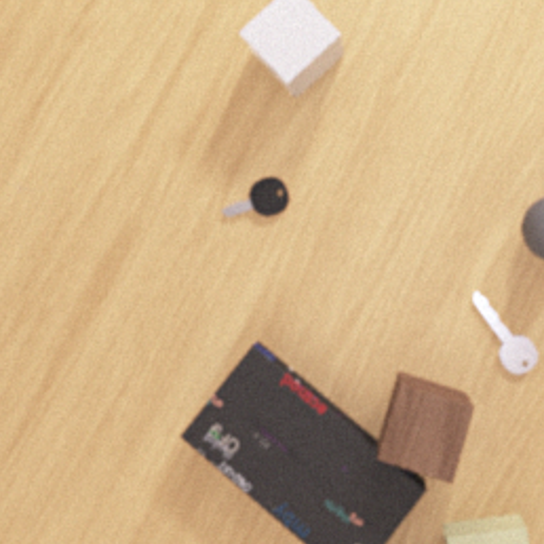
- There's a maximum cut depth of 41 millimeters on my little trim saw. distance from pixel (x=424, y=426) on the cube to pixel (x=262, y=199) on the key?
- 166 millimeters.
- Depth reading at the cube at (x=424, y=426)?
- 395 millimeters.
